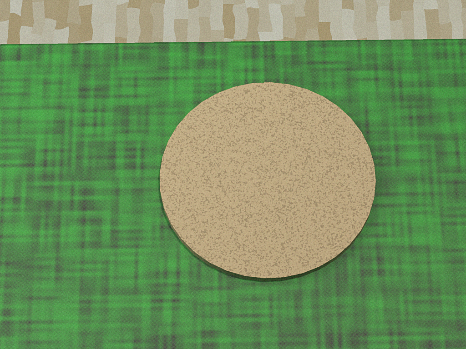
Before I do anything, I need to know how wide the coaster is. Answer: Approx. 9.4 cm.
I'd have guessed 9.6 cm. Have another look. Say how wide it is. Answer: Approx. 9.4 cm.
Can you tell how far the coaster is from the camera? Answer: Approx. 67 cm.
